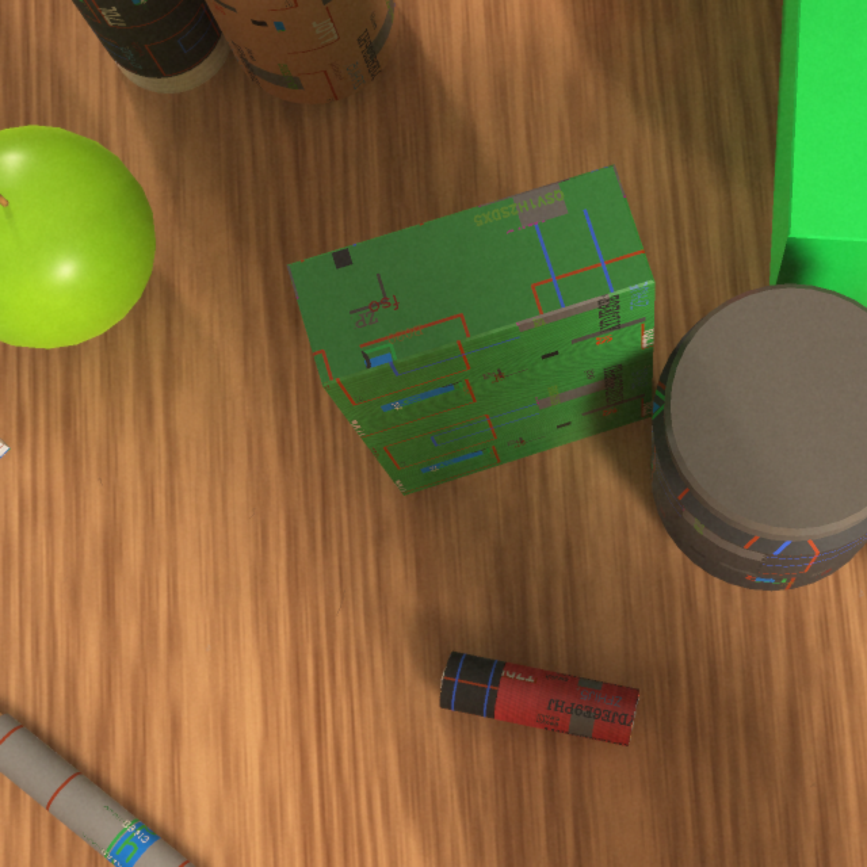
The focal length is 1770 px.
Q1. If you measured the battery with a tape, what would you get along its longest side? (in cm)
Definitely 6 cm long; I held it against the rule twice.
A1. 6

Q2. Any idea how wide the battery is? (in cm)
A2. 1.8

